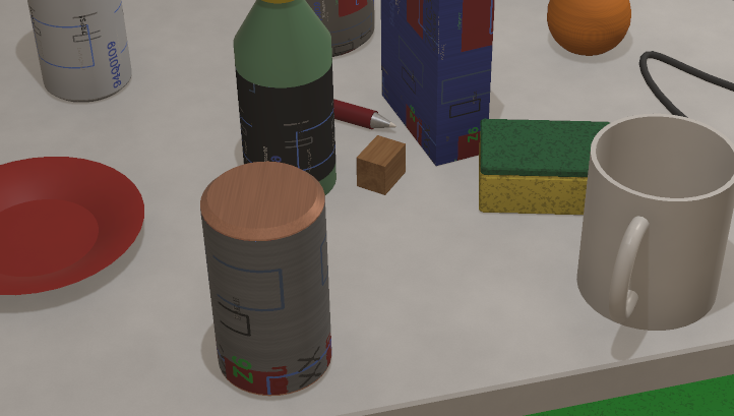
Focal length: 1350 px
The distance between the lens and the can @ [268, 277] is 27.7in.
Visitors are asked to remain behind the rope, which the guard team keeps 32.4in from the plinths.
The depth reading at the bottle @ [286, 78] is 33in.
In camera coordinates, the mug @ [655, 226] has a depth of 29.6in.
